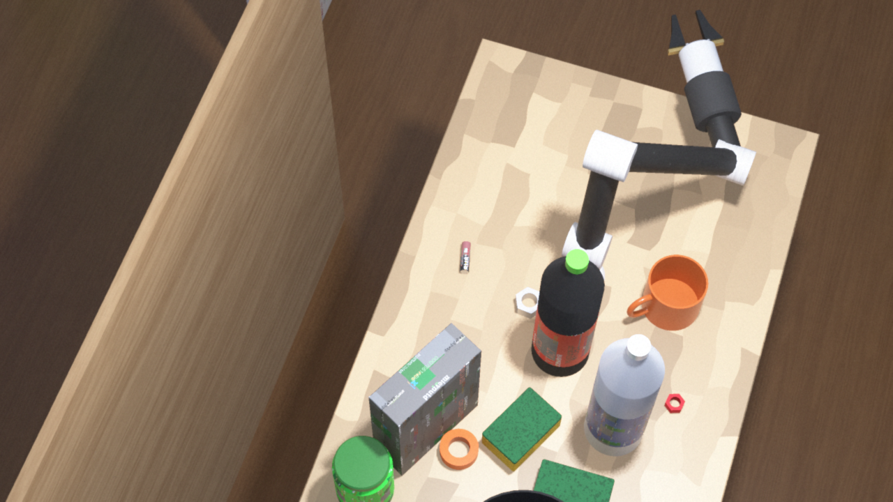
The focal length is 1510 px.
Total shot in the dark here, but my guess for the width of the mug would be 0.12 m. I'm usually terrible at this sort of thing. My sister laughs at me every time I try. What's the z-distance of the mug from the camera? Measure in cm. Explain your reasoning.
Real span: about 8.9 cm
Endpoints: (647, 282), (701, 303)
Span in pixels = sqrt((701 - 647)^2 + (303 - 282)^2) = 58 px
Depth = focal length * real span / span in pixels = 1510 * 8.9 / 58 = 231.7 cm
